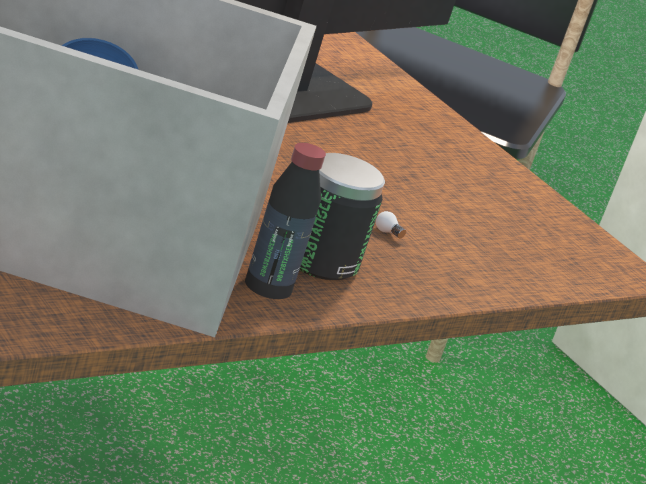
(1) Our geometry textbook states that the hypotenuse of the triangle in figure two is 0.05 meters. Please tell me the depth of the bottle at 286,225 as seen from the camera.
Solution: It's about 1.49 meters away.
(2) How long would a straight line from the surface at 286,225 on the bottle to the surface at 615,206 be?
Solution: 1.64 meters or so.
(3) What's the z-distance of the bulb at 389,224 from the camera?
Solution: 1.71 meters, roughly.
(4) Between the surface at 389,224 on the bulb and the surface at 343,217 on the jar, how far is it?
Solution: About 0.16 meters apart.
